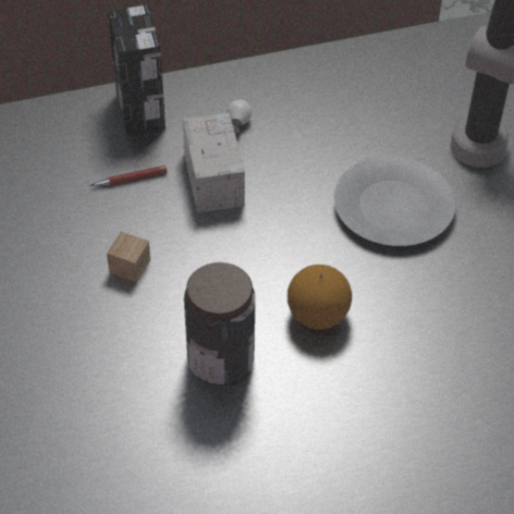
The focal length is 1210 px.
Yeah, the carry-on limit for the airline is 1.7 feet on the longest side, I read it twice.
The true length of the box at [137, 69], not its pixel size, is 0.6 feet.
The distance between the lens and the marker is 5.7 feet.
